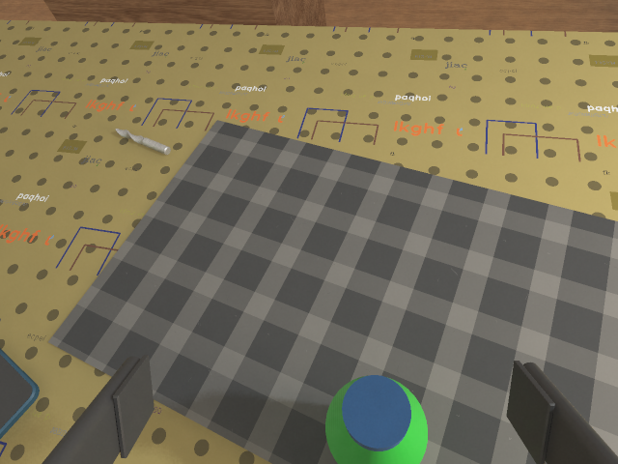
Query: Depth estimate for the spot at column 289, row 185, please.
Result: 46.7 cm.
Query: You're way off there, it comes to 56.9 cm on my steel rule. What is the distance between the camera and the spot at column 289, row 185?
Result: 56.9 cm.
